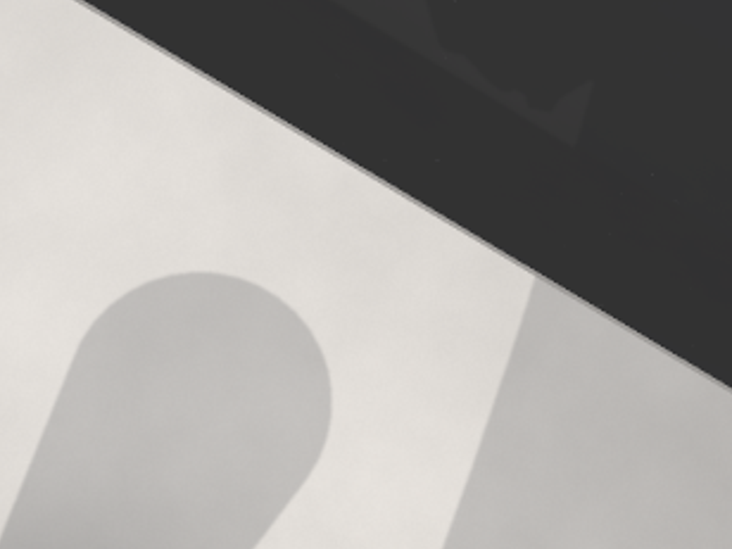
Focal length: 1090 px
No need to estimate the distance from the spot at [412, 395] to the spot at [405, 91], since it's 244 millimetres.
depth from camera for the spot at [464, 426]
383 millimetres.

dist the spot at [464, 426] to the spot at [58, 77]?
187 millimetres.

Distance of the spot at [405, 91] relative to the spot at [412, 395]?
244 millimetres.

